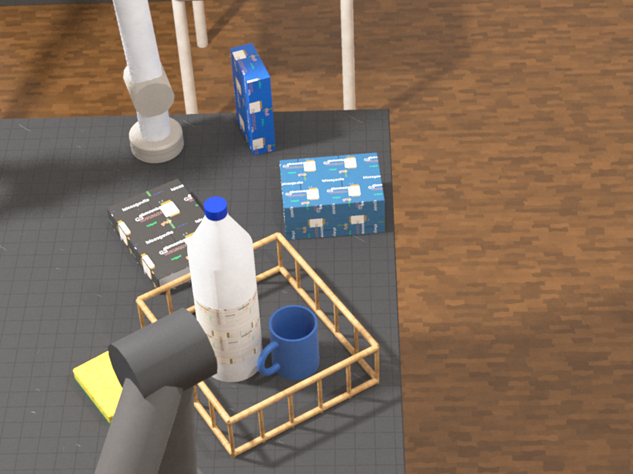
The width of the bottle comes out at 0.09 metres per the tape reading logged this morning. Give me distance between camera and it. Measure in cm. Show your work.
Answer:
Physical span = 9.0 cm (as stated)
Edges: (193, 292), (256, 285)
Span in pixels = √((256 - 193)² + (292 - 285)²) = 63 px
Focal length ≈ 1520 px
Depth = focal length · physical span / span in pixels = 1520 · 9.0 / 63 = 217.1 cm
